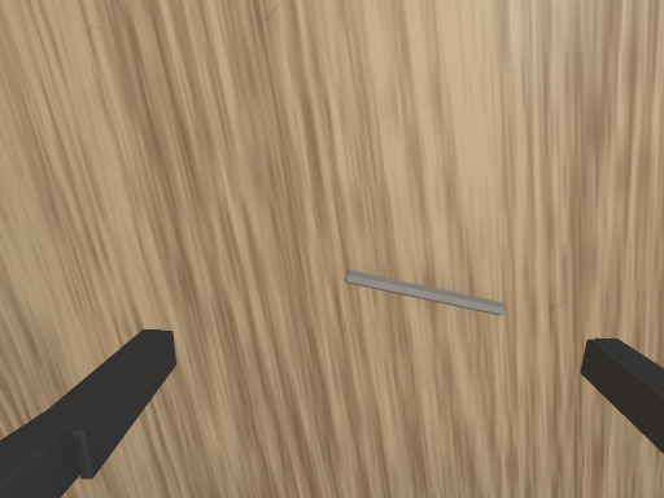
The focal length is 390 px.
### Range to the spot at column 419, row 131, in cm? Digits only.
18.8

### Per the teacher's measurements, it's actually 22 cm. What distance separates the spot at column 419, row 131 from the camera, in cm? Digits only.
22

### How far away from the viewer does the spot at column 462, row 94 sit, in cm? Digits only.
21.5

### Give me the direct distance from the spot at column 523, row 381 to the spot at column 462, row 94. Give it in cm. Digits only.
18.7

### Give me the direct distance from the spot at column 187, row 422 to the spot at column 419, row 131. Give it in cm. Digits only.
24.4

